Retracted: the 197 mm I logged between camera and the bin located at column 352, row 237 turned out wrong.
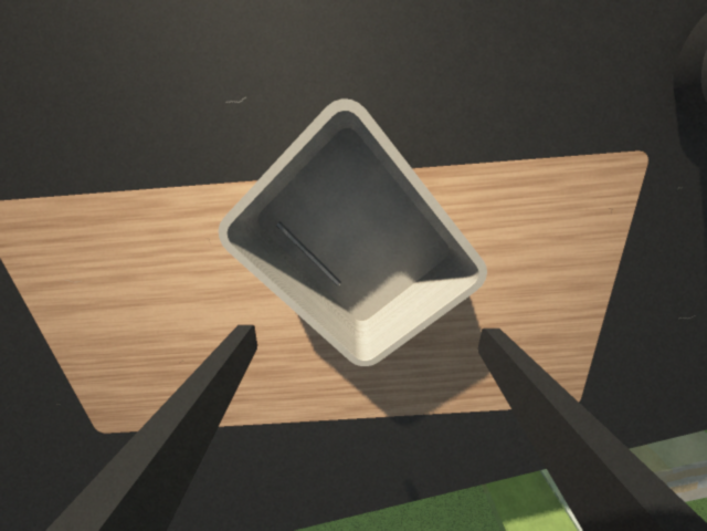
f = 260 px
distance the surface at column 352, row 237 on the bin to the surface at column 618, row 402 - 381 mm
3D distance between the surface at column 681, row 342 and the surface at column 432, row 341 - 275 mm
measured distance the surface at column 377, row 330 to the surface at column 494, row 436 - 242 mm
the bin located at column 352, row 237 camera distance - 240 mm
